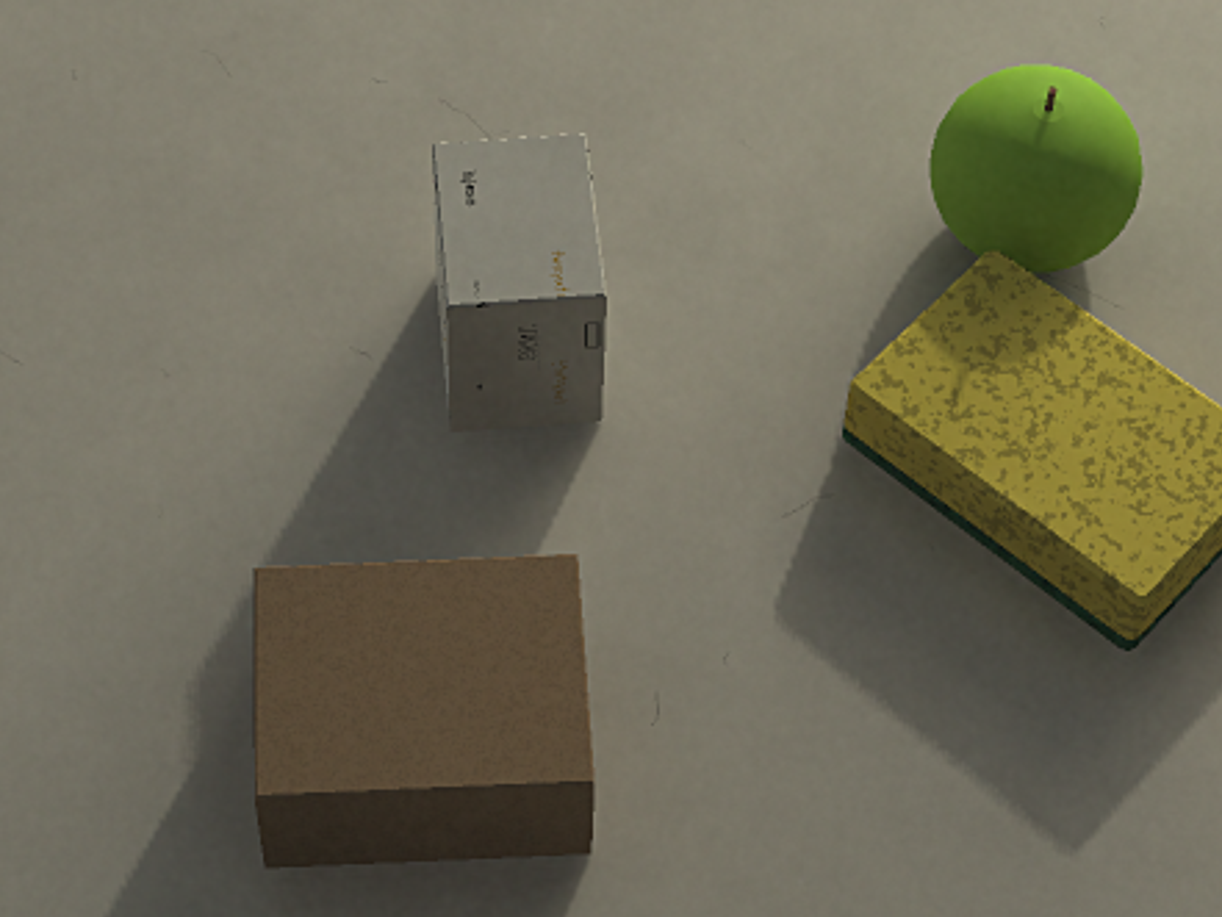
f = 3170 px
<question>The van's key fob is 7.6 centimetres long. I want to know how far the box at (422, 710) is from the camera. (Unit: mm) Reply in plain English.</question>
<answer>The box at (422, 710) sits 900 millimetres from the camera.</answer>
